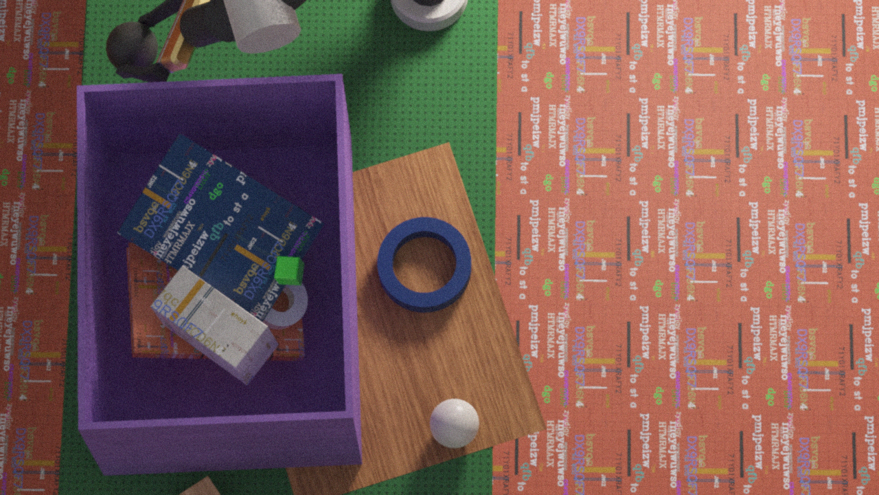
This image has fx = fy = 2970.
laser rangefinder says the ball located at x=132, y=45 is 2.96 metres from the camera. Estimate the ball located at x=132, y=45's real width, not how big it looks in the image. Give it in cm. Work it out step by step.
Distance: about 296.0 cm (from the question)
Edges: (105, 45), (157, 43)
Apparent size = sqrt((157 - 105)^2 + (45 - 43)^2) = 52 px
Actual size = distance * apparent size / focal length = 296.0 * 52 / 2970 = 5.2 cm
